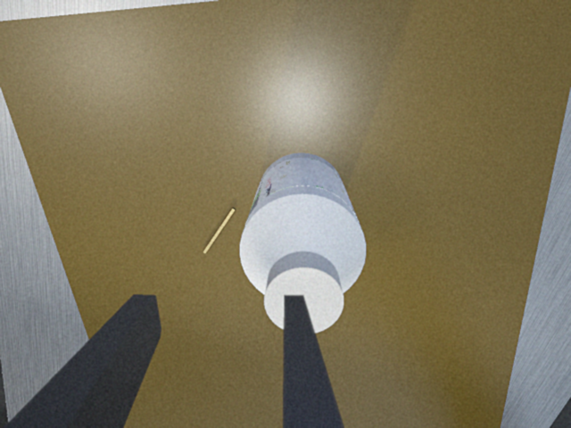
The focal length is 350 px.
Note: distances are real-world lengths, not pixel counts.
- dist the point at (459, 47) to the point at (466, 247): 13.8 centimeters
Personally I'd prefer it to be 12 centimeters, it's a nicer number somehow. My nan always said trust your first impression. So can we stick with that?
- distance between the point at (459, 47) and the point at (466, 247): 13.8 centimeters
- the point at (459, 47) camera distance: 21.4 centimeters
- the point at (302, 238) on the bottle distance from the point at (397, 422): 28 centimeters
